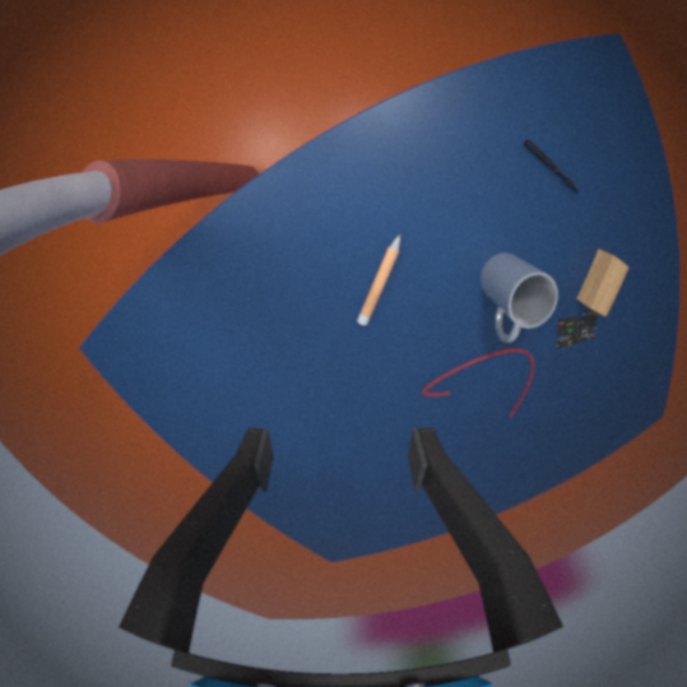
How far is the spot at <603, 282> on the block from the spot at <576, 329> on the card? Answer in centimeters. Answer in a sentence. As the crow flies, the spot at <603, 282> on the block to the spot at <576, 329> on the card is 10 cm.
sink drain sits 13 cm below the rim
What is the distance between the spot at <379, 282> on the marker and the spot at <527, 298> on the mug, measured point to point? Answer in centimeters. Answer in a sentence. Going straight from the spot at <379, 282> on the marker to the spot at <527, 298> on the mug covers 19.6 cm.
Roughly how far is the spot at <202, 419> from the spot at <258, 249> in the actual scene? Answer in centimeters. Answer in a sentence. As the crow flies, the spot at <202, 419> to the spot at <258, 249> is 32.6 cm.
